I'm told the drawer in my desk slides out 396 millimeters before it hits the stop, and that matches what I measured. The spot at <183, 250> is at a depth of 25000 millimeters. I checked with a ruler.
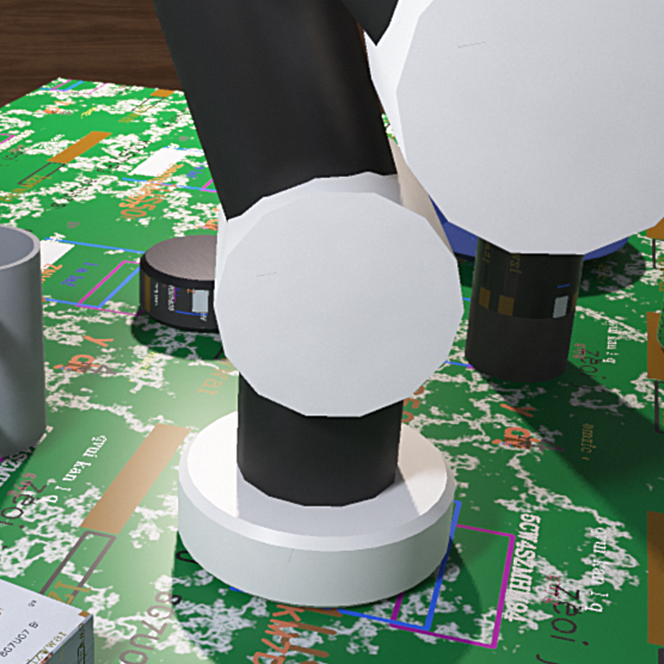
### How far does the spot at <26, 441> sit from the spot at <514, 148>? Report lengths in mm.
350 millimeters

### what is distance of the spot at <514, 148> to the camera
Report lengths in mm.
342 millimeters

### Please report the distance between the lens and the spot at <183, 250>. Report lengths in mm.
Roughly 772 millimeters. The 25000 millimeters figure must have the wrong number or unit.

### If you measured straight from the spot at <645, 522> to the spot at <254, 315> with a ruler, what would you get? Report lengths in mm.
236 millimeters

